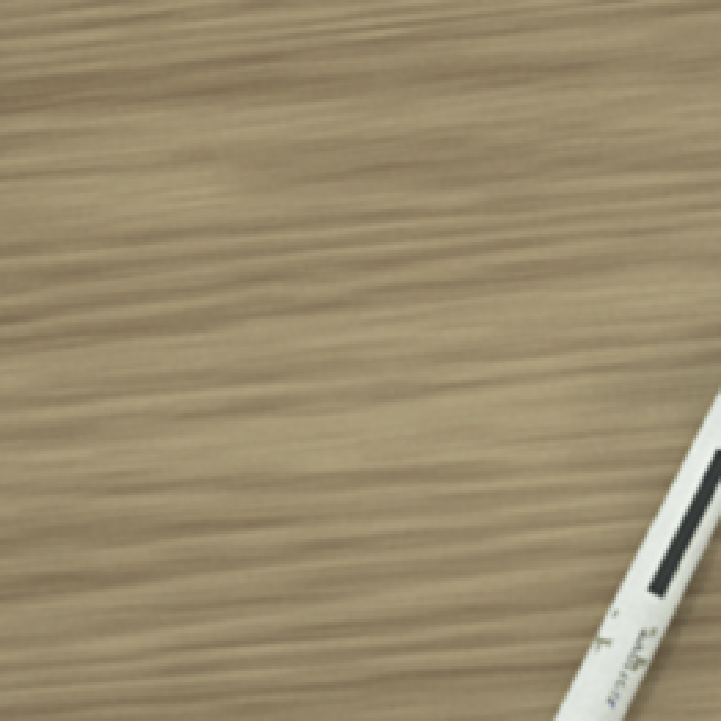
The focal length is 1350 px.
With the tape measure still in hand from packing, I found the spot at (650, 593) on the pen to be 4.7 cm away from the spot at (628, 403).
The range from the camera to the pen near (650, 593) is 26.2 cm.
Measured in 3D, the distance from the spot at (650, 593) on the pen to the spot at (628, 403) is 4.7 cm.
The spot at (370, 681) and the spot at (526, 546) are 4.3 cm apart.
